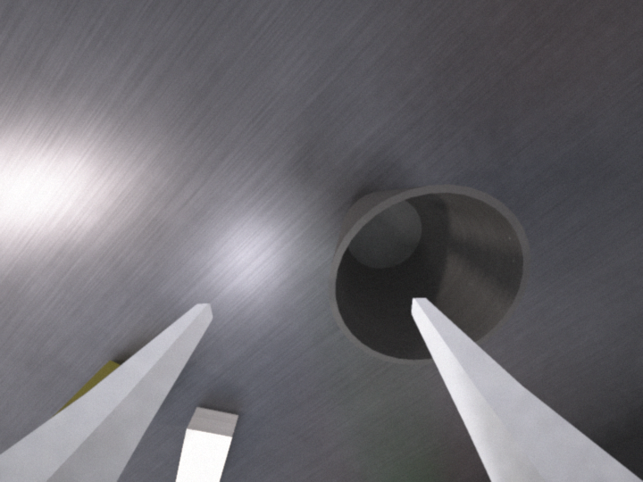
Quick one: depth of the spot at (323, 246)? 7.2 in
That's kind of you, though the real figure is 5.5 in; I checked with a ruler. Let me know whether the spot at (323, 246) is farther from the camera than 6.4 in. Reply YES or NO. NO
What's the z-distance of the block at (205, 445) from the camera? 6.7 in
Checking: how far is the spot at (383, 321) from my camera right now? 4.1 in
